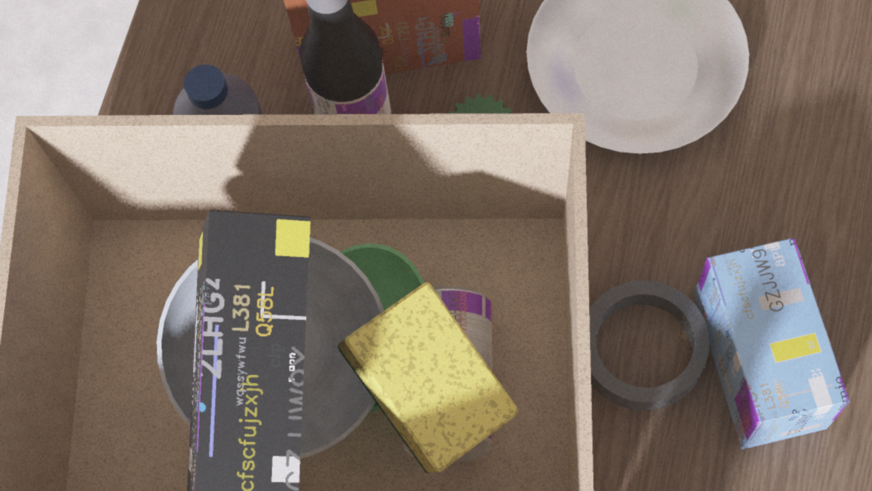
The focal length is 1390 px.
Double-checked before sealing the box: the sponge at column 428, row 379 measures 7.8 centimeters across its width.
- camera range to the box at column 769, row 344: 101.9 centimeters.
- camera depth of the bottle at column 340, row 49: 99.6 centimeters.
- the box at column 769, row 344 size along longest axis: 14.7 centimeters.
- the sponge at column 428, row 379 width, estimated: 7.8 centimeters.
